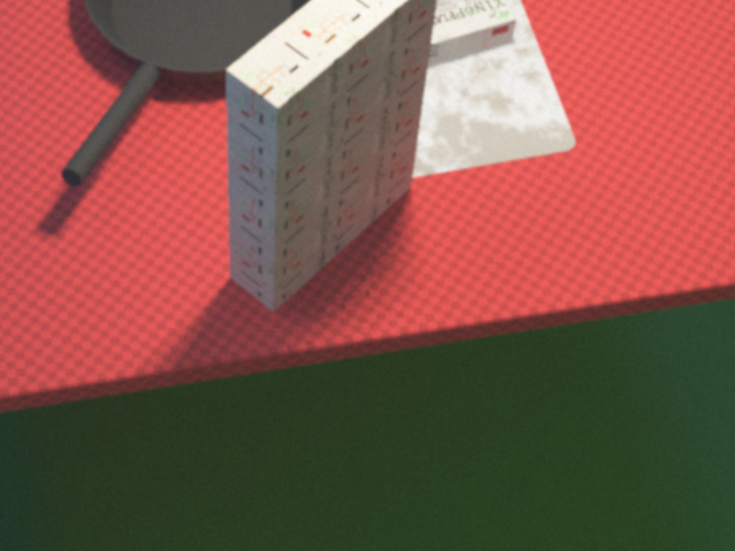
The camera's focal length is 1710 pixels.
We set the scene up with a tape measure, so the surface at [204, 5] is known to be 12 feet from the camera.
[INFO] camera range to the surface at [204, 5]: 12 feet
